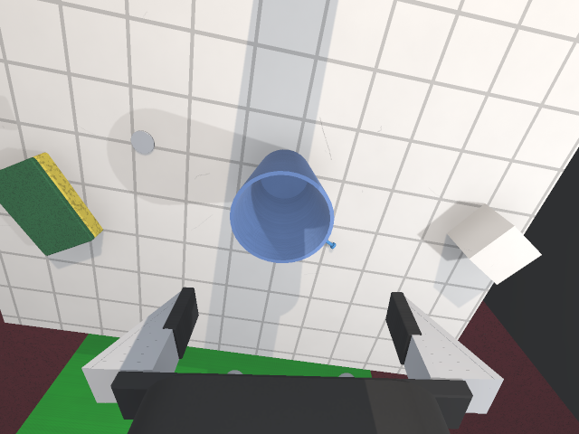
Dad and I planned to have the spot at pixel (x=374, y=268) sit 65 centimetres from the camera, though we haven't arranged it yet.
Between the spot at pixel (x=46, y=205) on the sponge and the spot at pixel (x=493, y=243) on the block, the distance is 45 centimetres.
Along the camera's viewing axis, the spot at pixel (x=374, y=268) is 38 centimetres out.
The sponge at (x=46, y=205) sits 32 centimetres from the camera.
